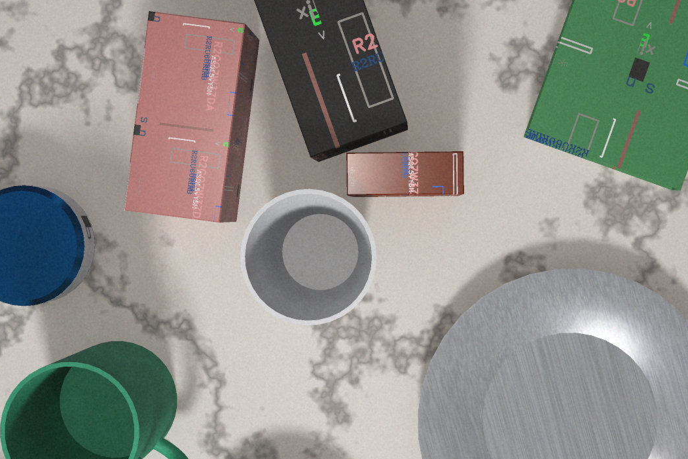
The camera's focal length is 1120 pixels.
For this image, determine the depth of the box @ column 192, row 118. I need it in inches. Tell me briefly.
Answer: Its depth is about 29.3 inches.
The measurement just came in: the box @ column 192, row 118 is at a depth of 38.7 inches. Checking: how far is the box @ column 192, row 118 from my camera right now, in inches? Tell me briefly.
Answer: The camera is 38.7 inches from the box @ column 192, row 118.
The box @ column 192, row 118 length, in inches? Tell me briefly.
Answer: 6.9 inches end to end.
